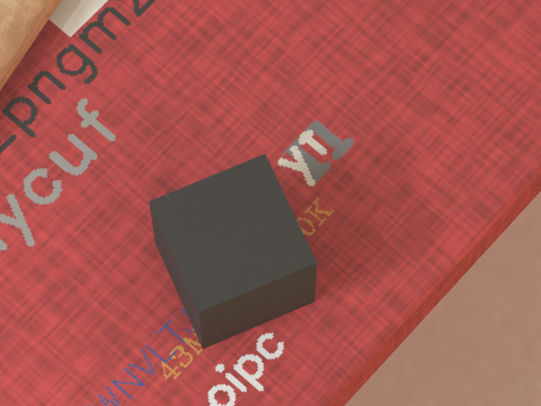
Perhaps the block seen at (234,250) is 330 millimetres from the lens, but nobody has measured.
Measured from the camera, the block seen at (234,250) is 706 millimetres away.
